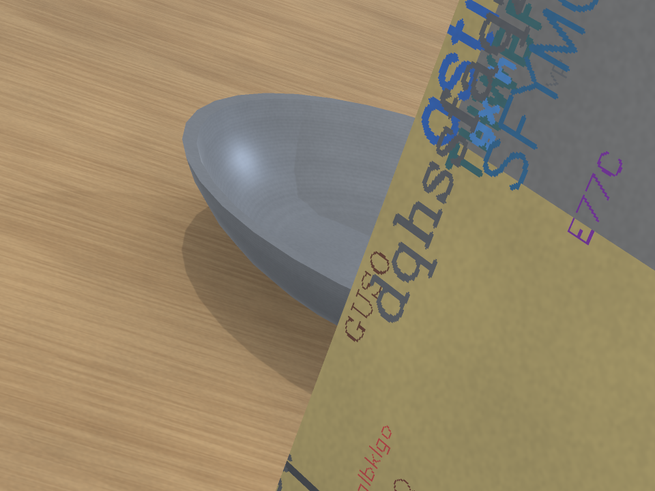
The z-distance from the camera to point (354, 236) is 31.9 cm.
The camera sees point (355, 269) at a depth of 30.3 cm.
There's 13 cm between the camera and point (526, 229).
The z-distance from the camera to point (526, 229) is 13 cm.
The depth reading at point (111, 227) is 29 cm.
